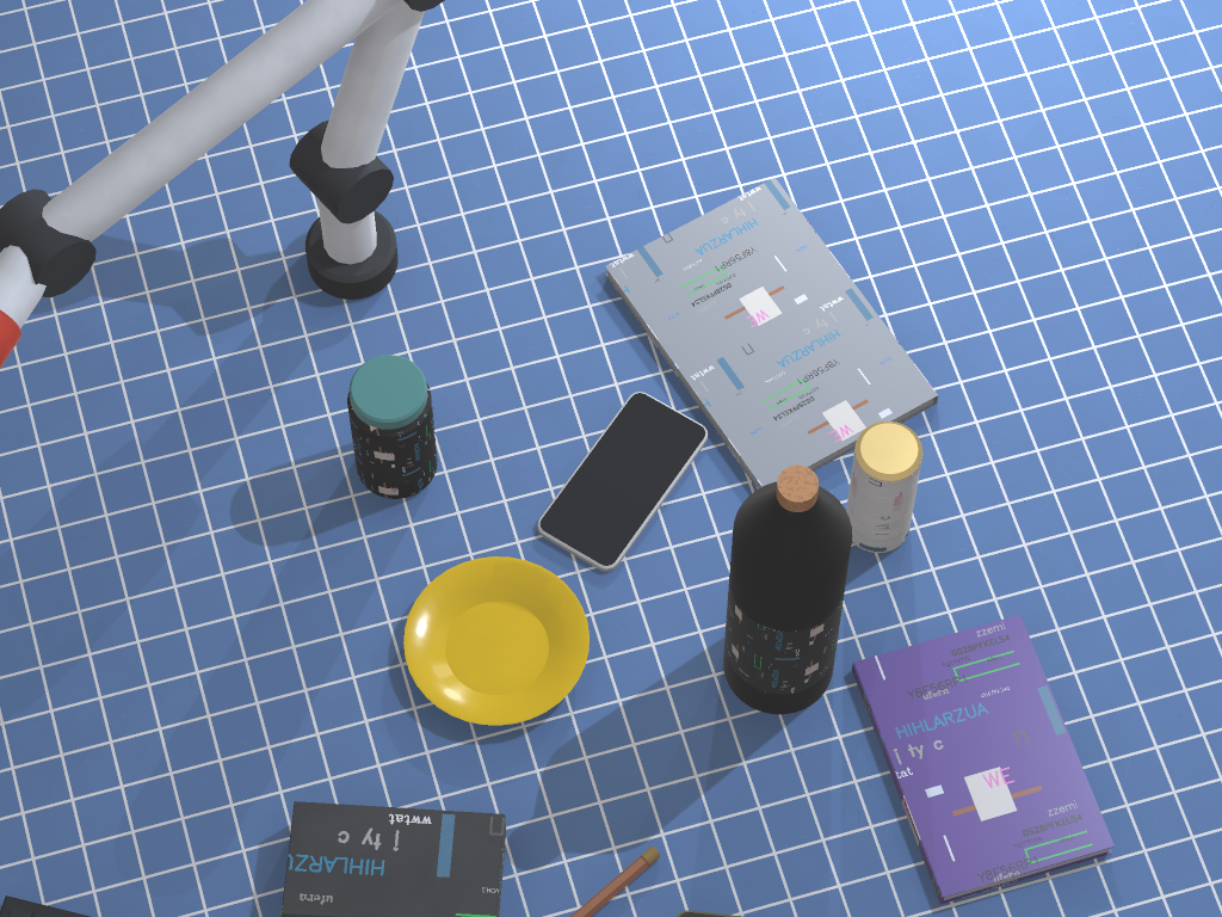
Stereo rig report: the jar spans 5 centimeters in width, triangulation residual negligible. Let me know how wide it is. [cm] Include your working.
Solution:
Physical size = 5.0 cm (given)
Answer: 5.0 cm
